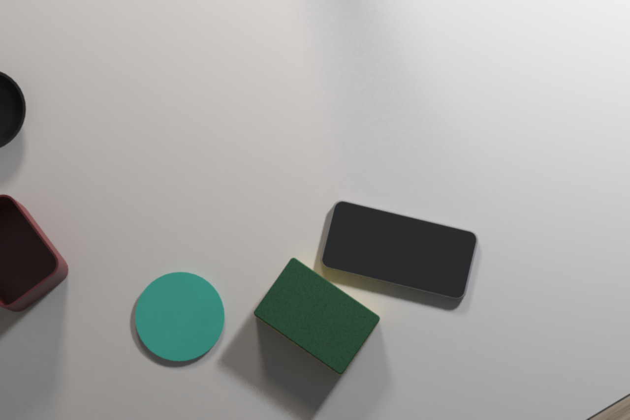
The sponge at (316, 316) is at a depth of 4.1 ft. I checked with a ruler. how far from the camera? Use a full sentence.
The distance from the camera to the sponge at (316, 316) is 4.1 ft.
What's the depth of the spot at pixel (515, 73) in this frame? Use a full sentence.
Along the camera's viewing axis, the spot at pixel (515, 73) is 4.3 ft out.
